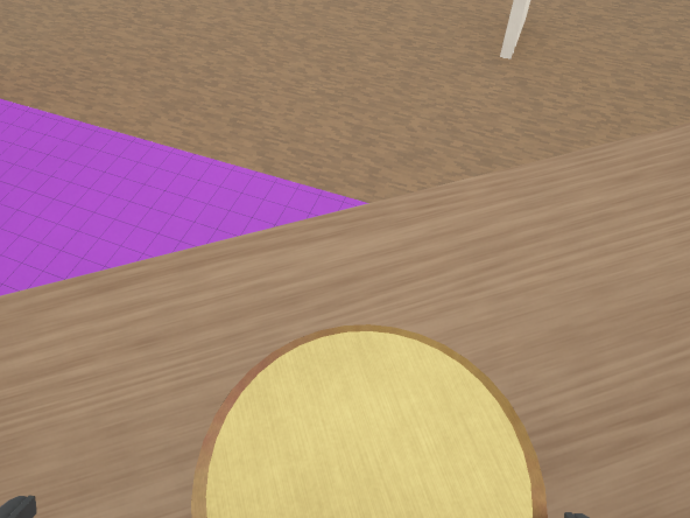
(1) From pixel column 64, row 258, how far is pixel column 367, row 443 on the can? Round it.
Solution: About 23 centimetres.
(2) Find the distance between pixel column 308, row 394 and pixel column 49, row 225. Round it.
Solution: About 24 centimetres.
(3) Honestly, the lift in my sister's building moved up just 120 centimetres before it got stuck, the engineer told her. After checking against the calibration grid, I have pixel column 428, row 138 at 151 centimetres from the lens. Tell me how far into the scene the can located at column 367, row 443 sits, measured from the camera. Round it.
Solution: About 11 centimetres.
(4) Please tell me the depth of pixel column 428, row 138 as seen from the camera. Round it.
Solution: 151 centimetres.
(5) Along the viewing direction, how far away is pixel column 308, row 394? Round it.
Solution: About 12 centimetres.
